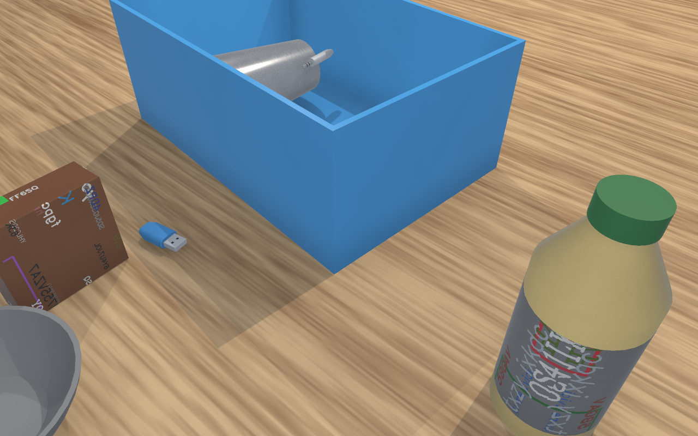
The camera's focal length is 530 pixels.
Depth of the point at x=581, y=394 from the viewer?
253 mm
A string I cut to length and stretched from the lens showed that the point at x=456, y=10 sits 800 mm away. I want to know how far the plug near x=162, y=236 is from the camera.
399 mm
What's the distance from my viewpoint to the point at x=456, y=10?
800 mm
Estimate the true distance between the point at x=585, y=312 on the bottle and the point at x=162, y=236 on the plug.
298 mm
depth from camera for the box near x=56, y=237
338 mm
